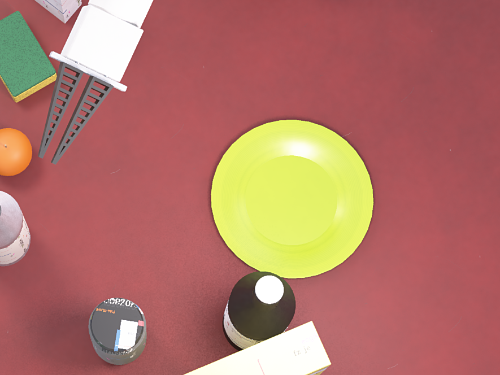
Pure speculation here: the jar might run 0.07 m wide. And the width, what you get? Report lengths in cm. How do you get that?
Distance from the camera ≈ 190.3 cm
Opposite edges: (89, 332), (146, 330)
Size in pixels = √((146 − 89)² + (332 − 330)²) = 57 px
Focal length ≈ 1630 px
Physical size = distance from the camera × size in pixels ÷ focal length = 190.3 × 57 ÷ 1630 = 6.7 cm
